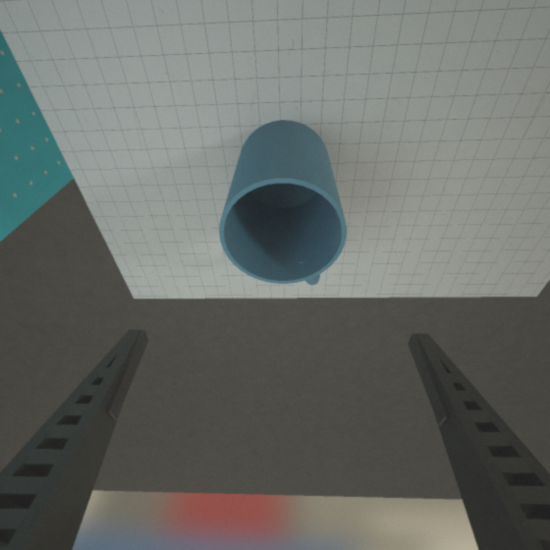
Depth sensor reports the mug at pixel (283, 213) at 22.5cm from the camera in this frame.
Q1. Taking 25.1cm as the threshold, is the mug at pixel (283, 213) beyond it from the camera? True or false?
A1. false

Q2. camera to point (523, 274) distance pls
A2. 27.1cm

